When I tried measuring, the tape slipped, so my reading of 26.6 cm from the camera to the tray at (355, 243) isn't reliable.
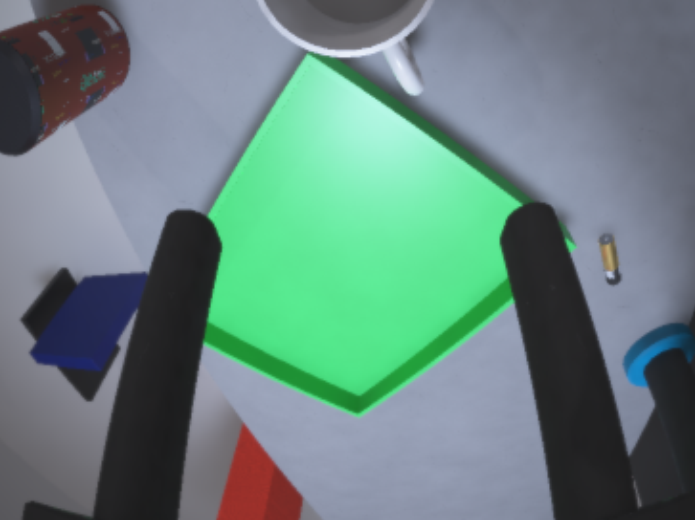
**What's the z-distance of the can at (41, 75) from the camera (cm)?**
Around 19 cm

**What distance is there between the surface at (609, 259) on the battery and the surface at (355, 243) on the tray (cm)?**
Around 21.3 cm

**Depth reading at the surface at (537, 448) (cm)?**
Around 56.1 cm

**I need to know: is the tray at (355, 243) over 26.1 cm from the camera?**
Yes

